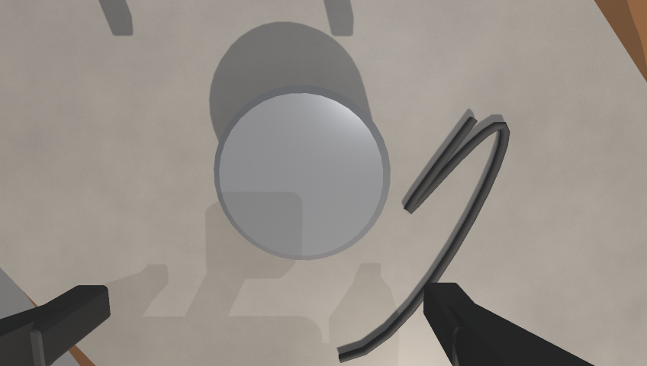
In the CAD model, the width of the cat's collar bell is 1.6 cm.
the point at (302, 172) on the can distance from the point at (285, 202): 1.6 cm
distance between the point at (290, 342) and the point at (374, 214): 10.9 cm
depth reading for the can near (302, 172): 15.6 cm
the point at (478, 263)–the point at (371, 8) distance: 15.5 cm
